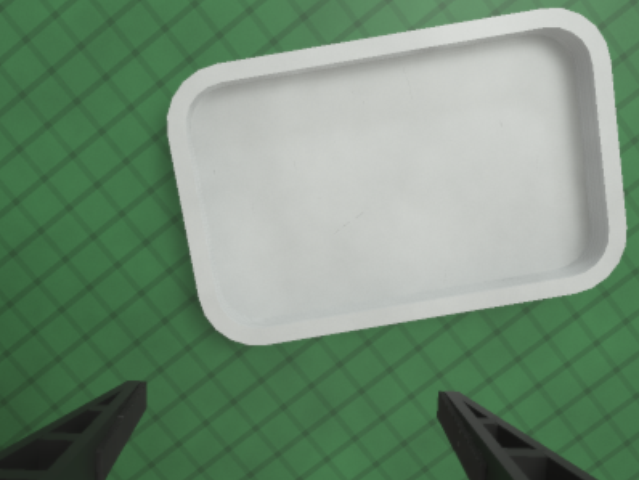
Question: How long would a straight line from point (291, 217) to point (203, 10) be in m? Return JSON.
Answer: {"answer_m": 0.1}

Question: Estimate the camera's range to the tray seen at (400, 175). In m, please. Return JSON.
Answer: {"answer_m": 0.253}

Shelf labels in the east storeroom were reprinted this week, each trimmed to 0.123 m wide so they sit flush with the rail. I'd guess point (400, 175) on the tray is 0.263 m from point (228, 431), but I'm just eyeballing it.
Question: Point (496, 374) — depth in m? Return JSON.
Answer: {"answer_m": 0.276}

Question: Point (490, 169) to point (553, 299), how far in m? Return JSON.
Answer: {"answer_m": 0.07}

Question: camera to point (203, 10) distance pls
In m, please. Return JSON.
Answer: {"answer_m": 0.237}

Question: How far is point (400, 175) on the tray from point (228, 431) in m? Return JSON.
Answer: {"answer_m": 0.147}

